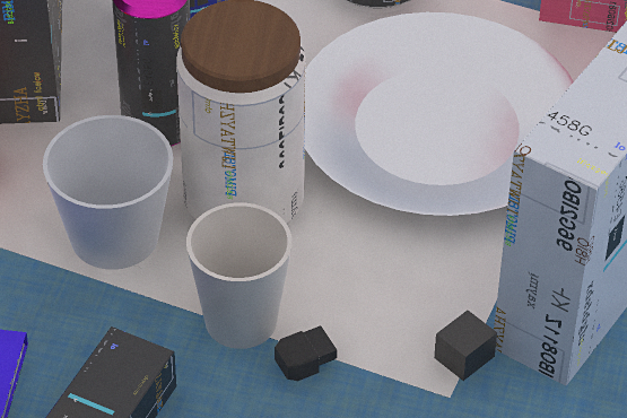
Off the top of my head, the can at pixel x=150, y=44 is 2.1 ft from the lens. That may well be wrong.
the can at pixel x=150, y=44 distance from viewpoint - 4.8 ft.
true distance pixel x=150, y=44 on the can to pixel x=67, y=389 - 0.8 ft.
